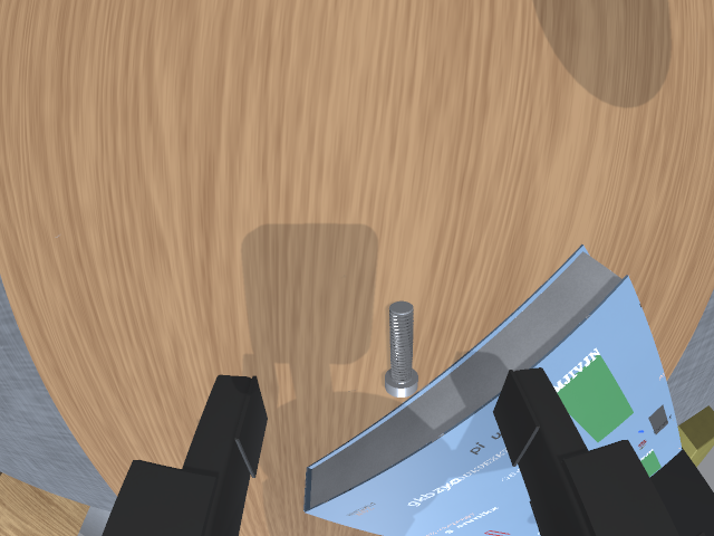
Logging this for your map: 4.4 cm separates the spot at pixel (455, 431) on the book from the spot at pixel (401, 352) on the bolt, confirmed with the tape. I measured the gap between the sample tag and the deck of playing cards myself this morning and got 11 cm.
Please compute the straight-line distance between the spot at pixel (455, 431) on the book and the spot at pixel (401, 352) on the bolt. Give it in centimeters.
4.4 cm
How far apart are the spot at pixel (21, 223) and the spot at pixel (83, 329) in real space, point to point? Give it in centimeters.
approx. 6.9 cm
